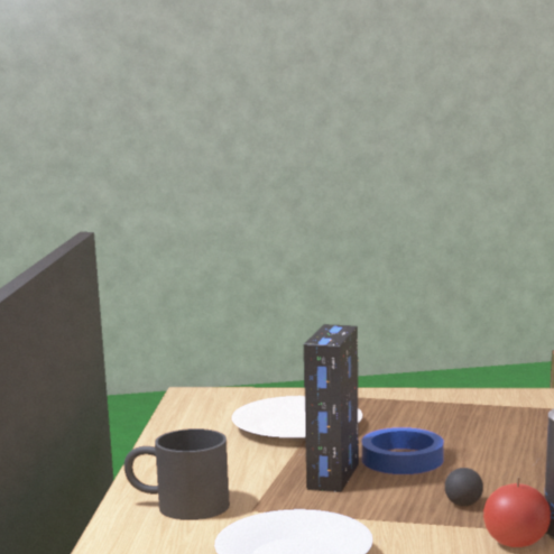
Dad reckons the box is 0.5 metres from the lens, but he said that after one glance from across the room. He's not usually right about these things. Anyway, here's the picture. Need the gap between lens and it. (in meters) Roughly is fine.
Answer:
1.3 metres
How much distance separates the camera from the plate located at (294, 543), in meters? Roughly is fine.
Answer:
1.2 metres
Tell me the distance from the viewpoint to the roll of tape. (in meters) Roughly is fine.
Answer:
1.4 metres
